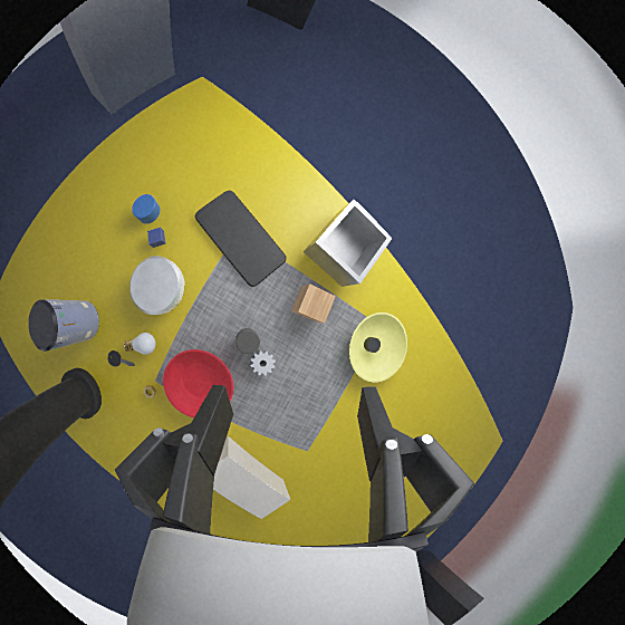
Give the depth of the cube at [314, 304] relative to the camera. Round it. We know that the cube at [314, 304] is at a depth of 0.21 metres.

0.21 metres

